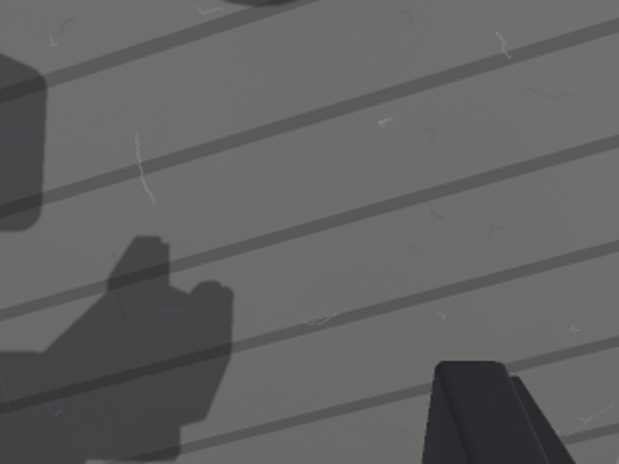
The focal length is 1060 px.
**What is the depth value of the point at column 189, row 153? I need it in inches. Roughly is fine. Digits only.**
8

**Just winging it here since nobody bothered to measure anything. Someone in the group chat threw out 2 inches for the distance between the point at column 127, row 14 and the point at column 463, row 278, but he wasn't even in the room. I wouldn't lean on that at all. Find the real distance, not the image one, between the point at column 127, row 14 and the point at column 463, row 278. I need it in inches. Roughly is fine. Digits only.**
3

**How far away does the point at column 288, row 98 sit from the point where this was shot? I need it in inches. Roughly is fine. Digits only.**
8

